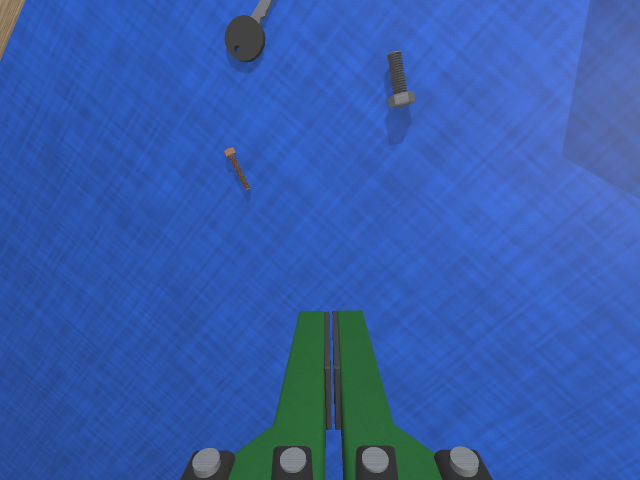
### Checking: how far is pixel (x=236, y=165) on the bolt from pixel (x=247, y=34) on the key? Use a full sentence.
From pixel (x=236, y=165) on the bolt to pixel (x=247, y=34) on the key it is 7.6 centimeters.

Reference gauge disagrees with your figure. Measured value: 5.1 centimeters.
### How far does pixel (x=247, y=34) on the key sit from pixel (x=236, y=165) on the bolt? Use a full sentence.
Pixel (x=236, y=165) on the bolt and pixel (x=247, y=34) on the key are 5.1 centimeters apart.

